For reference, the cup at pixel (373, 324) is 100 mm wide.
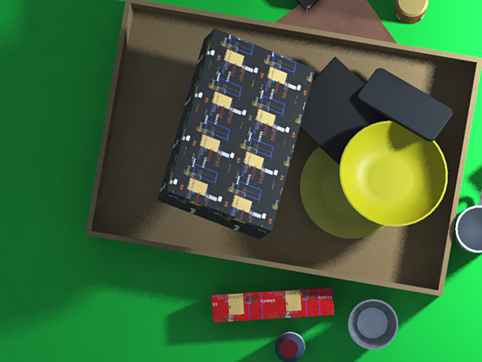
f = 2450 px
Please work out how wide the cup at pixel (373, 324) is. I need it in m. 0.1
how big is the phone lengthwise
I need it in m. 0.18
